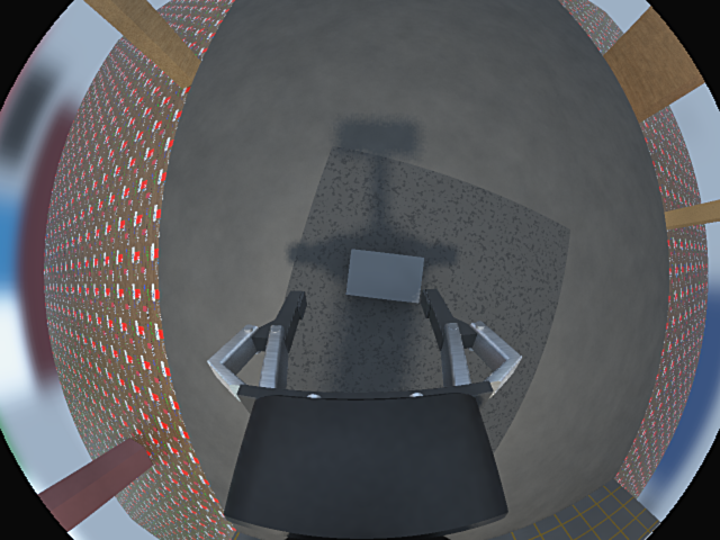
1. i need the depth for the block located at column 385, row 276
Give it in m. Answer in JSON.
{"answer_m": 0.197}
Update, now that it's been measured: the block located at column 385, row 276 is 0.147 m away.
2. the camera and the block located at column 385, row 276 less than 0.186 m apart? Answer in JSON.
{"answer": true}
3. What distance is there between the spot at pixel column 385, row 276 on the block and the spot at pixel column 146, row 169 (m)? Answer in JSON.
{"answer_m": 1.341}
